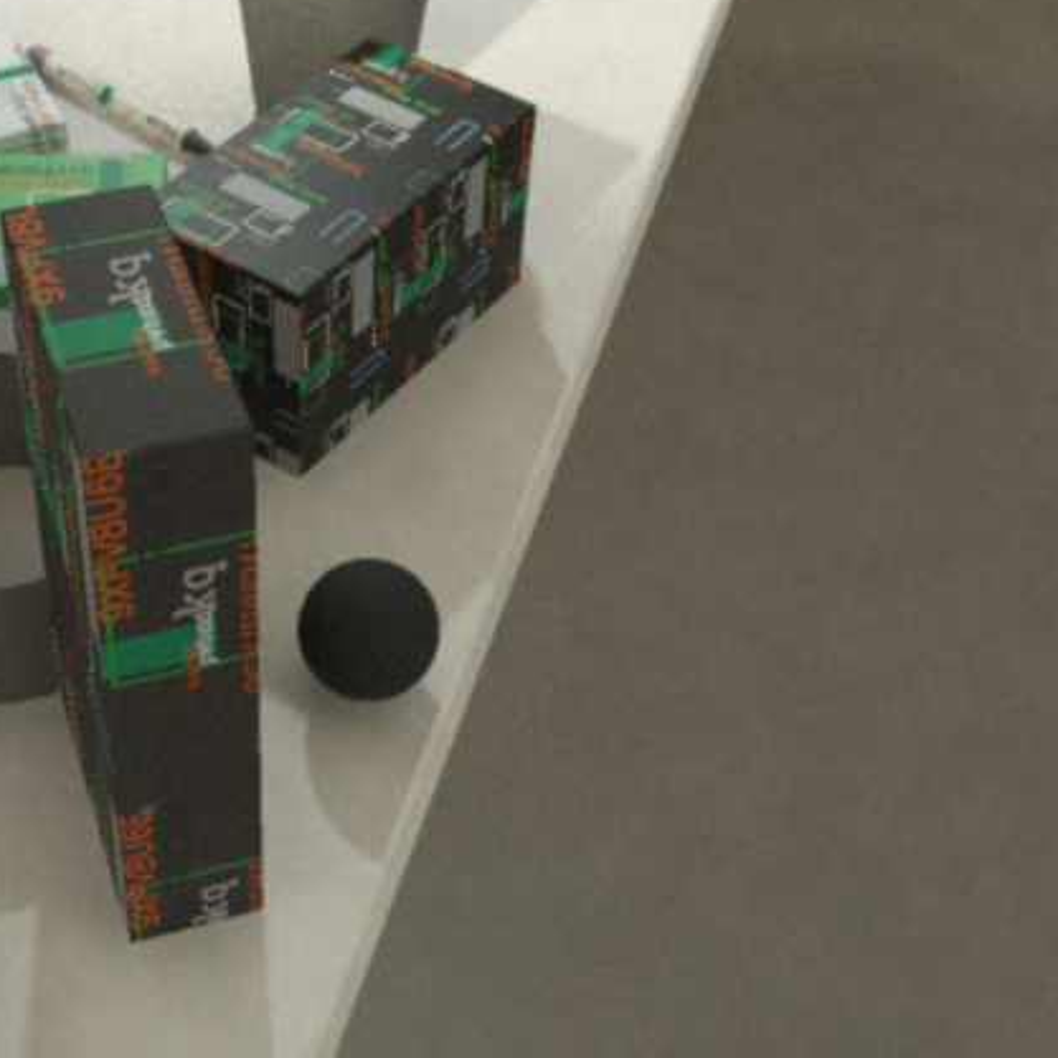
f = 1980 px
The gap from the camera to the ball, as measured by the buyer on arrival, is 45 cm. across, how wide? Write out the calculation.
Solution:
Depth = 45.0 cm (given)
Edge pixels: (319, 579), (419, 679)
Apparent size = sqrt((419 - 319)^2 + (679 - 579)^2) = 141 px
Actual size = depth * apparent size / focal length = 45.0 * 141 / 1980 = 3.2 cm
